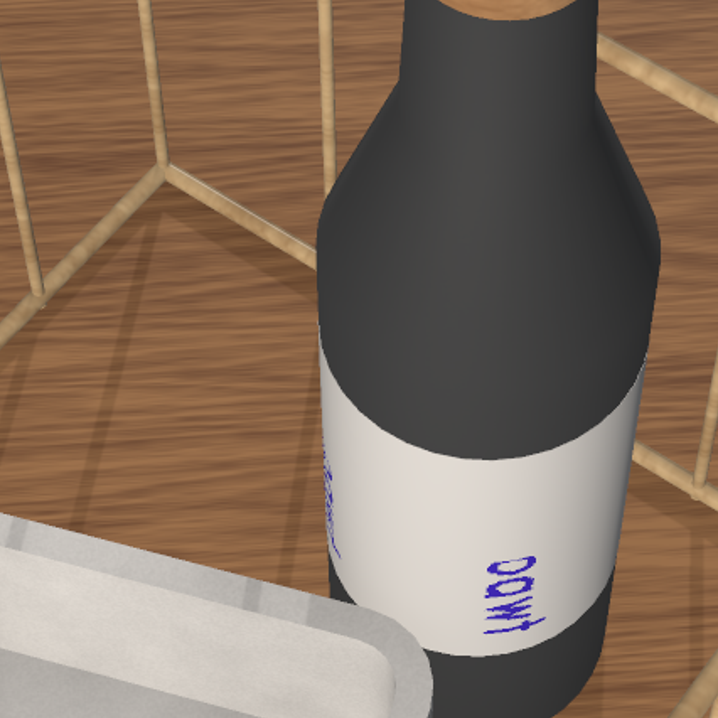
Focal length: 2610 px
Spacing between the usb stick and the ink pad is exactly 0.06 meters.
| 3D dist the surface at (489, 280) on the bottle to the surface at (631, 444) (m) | 0.08 |
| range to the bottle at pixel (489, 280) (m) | 0.42 |
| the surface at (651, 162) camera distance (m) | 0.64 |
